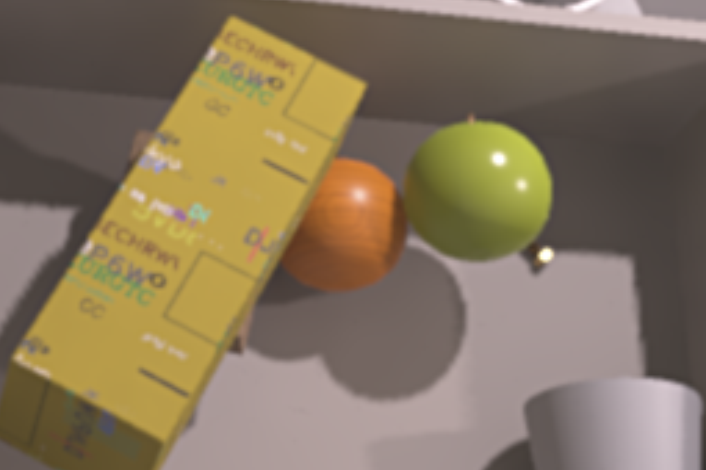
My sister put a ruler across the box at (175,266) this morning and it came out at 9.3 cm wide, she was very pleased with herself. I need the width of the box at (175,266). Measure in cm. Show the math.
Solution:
Physical size = 9.3 cm (your figure)
So the width is 9.3 cm.
